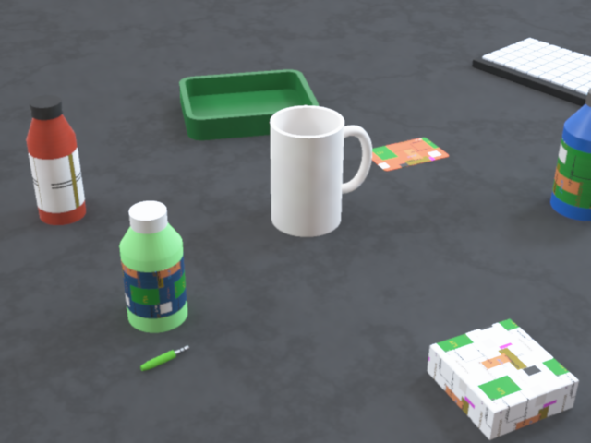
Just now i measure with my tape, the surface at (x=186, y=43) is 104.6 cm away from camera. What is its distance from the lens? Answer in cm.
104.6 cm
